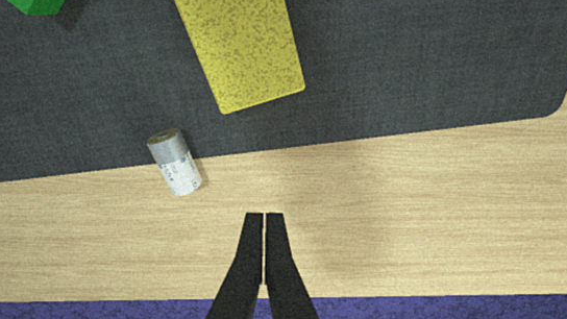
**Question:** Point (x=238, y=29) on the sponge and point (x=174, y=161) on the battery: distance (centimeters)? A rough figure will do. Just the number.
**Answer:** 13

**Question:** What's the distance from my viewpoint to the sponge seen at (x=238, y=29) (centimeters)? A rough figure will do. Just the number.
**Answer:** 19

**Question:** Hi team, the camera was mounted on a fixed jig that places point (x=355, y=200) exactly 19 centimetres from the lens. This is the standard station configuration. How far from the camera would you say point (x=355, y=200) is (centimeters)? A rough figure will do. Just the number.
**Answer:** 19

